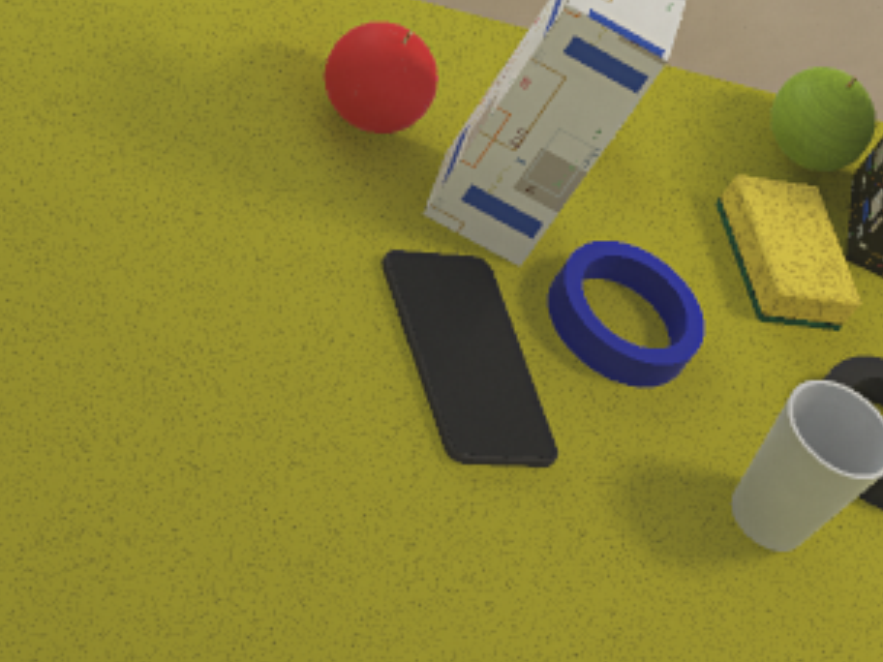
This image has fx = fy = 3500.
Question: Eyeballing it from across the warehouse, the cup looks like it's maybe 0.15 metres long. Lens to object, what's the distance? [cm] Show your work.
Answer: Actual span ≈ 10.8 cm
Edges: (743, 527), (866, 403)
Apparent span = sqrt((866 - 743)^2 + (527 - 403)^2) = 175 px
Distance = focal length * actual span / apparent span = 3500 * 10.8 / 175 = 216.0 cm
